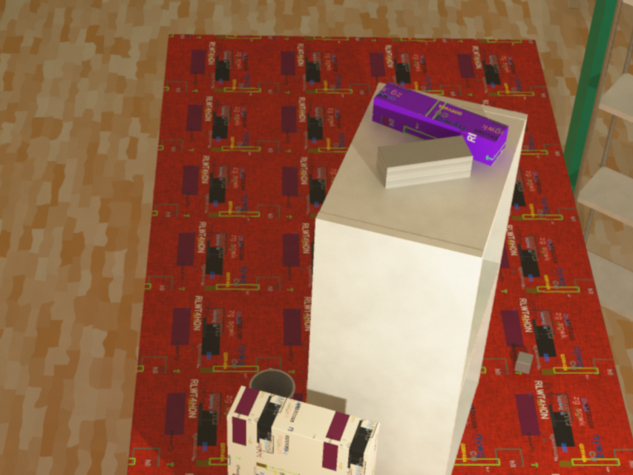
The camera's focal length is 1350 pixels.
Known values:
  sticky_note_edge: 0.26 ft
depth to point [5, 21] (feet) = 15
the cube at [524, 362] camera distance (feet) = 7
